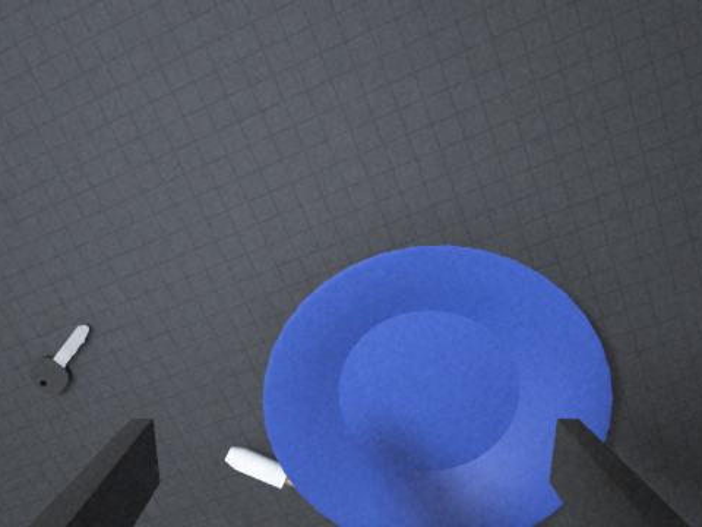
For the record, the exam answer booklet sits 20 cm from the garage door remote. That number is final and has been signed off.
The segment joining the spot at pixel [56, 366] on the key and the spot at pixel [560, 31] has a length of 29.3 cm.
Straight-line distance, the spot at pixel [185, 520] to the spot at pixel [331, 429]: 11.5 cm.
